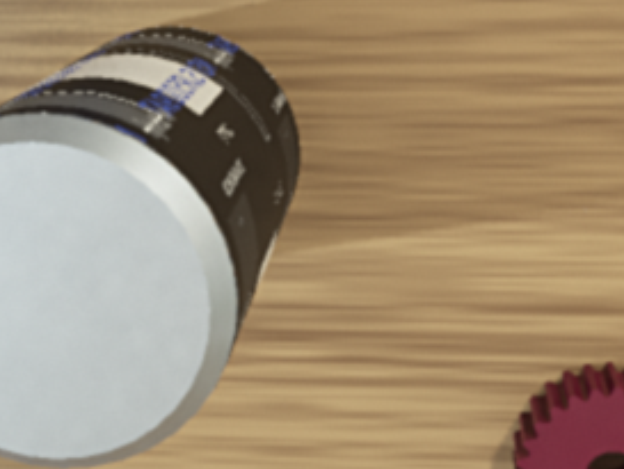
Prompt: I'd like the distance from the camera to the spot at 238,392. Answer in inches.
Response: Somewhere near 14.1 inches.

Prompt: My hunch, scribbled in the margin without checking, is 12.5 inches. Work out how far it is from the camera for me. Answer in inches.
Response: Depth: 14.1 inches.

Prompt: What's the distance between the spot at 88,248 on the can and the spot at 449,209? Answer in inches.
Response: Roughly 5.5 inches in a straight line.

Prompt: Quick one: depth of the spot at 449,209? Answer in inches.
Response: 13.2 inches.

